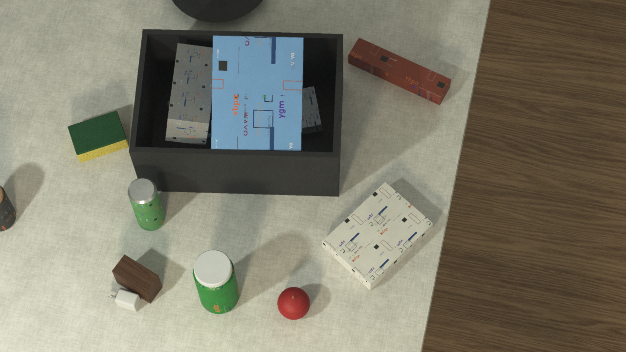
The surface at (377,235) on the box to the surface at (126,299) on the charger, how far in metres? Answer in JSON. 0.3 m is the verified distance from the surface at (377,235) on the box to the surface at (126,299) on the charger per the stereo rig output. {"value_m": 0.3}
